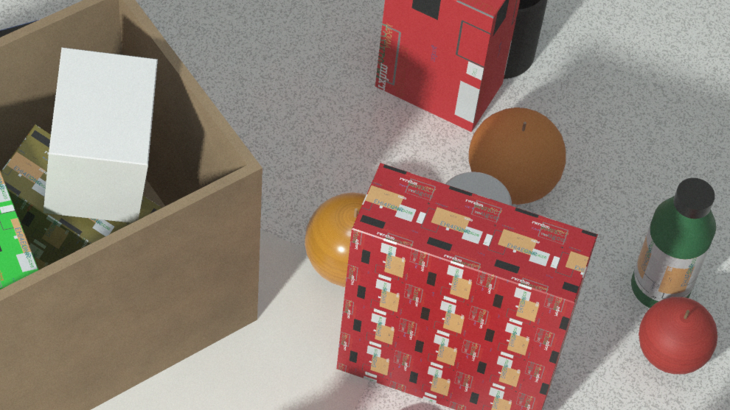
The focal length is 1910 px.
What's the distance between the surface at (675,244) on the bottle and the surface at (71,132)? approximately 48 centimetres
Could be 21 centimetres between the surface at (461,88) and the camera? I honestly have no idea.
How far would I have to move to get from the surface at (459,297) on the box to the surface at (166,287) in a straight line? approximately 22 centimetres
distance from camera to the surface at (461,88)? approximately 163 centimetres
